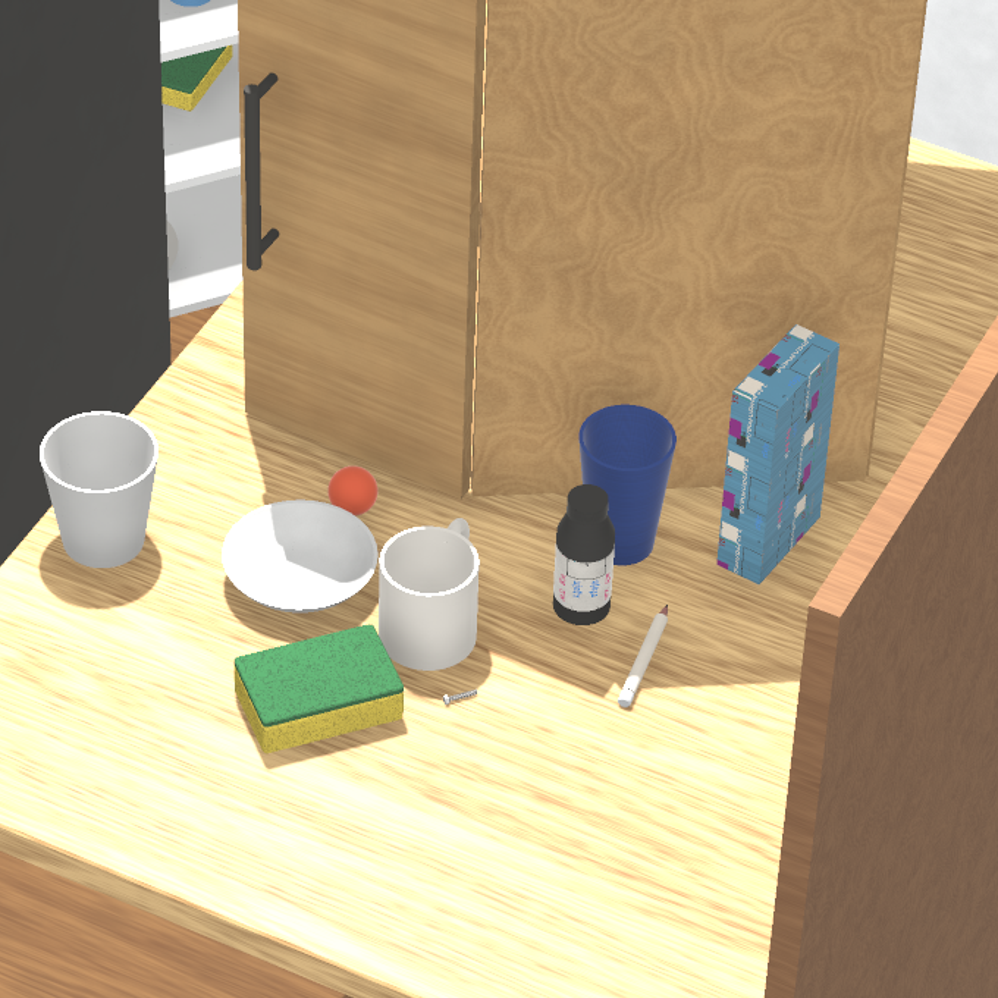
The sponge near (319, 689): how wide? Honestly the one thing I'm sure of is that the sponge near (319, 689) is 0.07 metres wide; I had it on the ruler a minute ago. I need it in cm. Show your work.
Real span = 7.0 cm (your figure)
There's nothing to calculate: the width is 7.0 cm.
